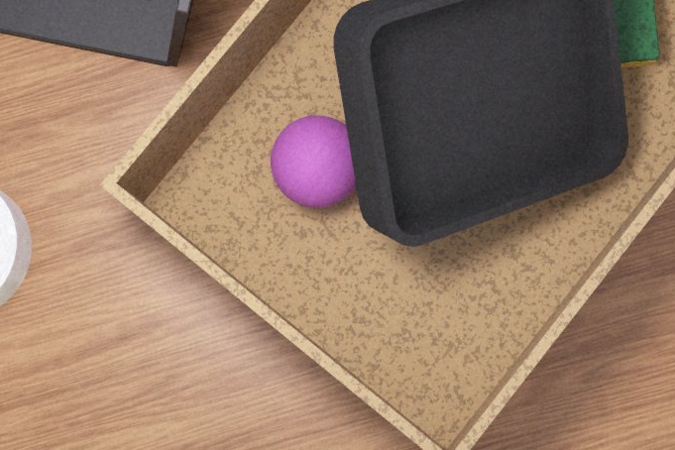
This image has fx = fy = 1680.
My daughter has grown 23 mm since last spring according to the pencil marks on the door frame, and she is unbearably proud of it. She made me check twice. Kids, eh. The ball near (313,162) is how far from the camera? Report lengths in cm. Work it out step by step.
True span ≈ 5.7 cm
Edge pixels: (272, 169), (350, 156)
Span in pixels = sqrt((350 - 272)^2 + (169 - 156)^2) = 79 px
Distance from the camera = focal length * true span / span in pixels = 1680 * 5.7 / 79 = 121.2 cm
